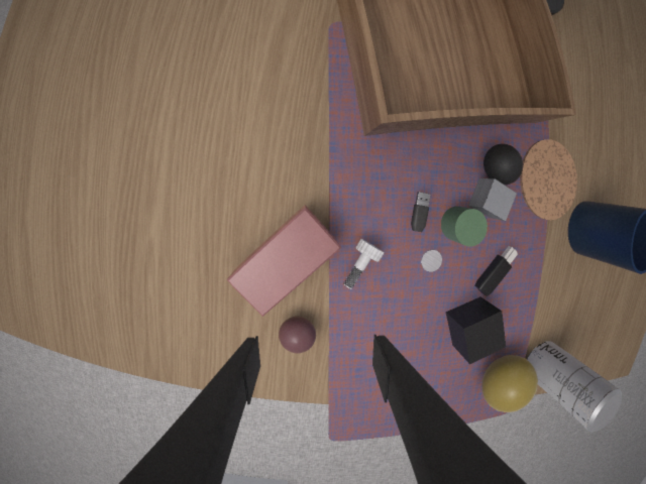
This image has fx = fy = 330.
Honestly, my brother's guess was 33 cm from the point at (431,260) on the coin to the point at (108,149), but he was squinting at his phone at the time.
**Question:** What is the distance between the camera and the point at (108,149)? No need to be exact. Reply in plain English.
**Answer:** The depth is 27 cm.

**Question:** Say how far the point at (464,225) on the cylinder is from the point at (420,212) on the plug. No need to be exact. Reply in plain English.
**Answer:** Roughly 4 cm in a straight line.

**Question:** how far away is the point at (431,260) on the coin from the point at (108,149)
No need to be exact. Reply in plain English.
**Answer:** Close to 34 cm.

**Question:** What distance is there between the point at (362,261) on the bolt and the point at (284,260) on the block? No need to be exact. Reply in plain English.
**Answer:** It comes to 7 cm.

